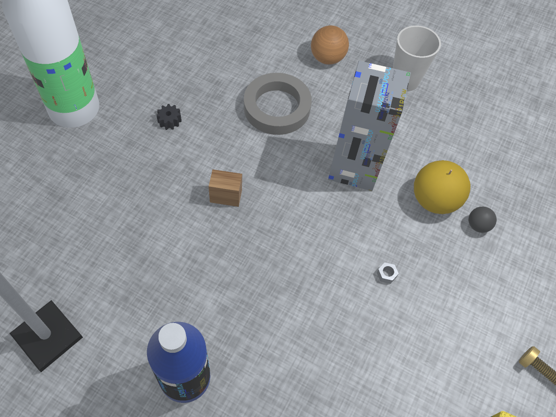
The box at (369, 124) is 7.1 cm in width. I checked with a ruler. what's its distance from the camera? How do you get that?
Real size = 7.1 cm (as stated)
Edges: (342, 119), (393, 132)
Size in pixels = sqrt((393 - 342)^2 + (132 - 119)^2) = 53 px
Focal length ≈ 610 px
Distance from the camera = focal length * real size / size in pixels = 610 * 7.1 / 53 = 81.7 cm
